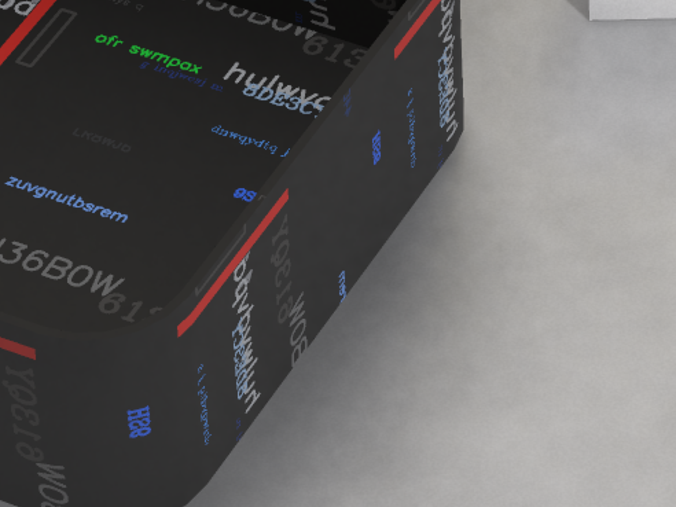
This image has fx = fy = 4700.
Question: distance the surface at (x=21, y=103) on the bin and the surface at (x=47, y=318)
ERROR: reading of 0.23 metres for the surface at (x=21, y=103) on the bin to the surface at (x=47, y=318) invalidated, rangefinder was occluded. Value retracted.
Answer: As the crow flies, the surface at (x=21, y=103) on the bin to the surface at (x=47, y=318) is 0.09 metres.

